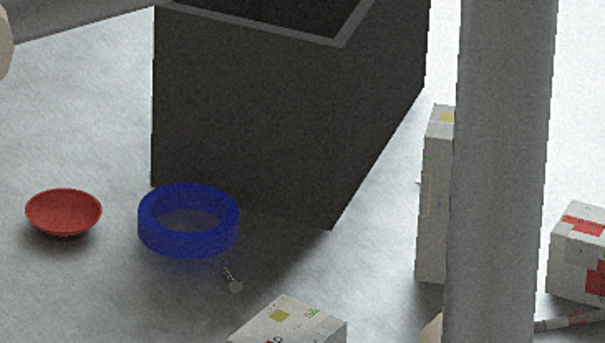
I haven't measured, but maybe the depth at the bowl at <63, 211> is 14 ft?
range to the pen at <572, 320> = 11.2 ft
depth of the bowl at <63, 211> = 11.6 ft
